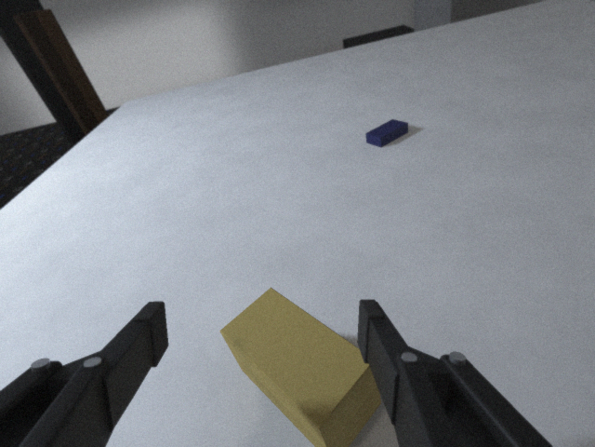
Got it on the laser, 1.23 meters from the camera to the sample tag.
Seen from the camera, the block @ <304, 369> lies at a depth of 0.16 meters.
